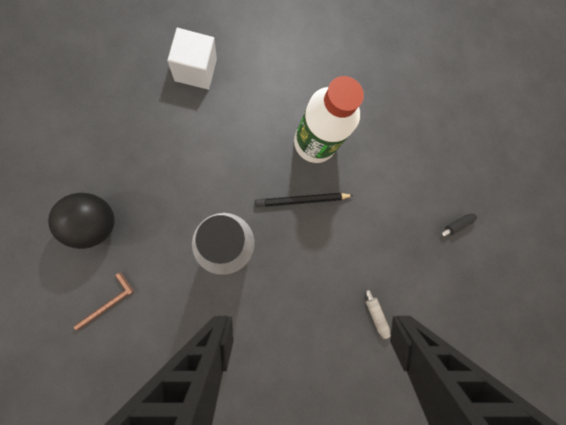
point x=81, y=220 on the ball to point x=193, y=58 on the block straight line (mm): 185
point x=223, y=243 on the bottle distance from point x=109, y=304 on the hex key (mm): 177
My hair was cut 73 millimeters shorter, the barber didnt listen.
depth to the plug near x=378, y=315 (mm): 325
